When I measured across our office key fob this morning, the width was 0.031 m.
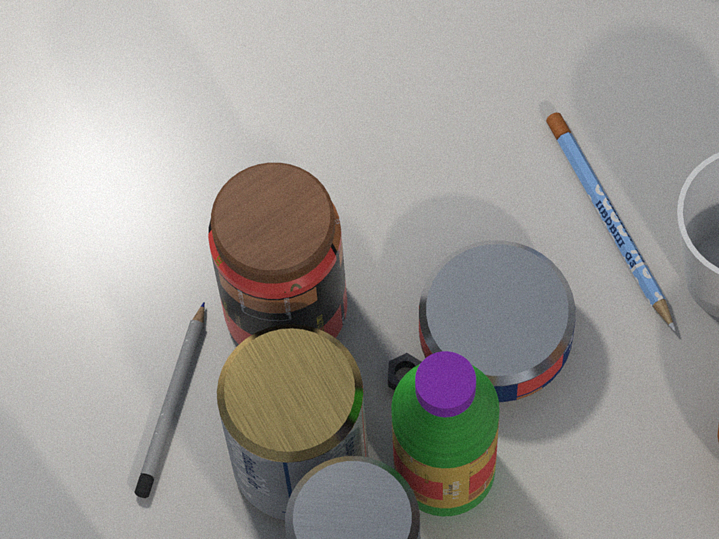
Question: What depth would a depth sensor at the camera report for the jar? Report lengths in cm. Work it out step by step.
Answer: True span: about 6.7 cm
Edge pixels: (212, 258), (342, 246)
Apparent span = sqrt((342 - 212)^2 + (258 - 246)^2) = 131 px
Focal length: about 2500 px
Depth = focal length * true span / apparent span = 2500 * 6.7 / 131 = 127.9 cm
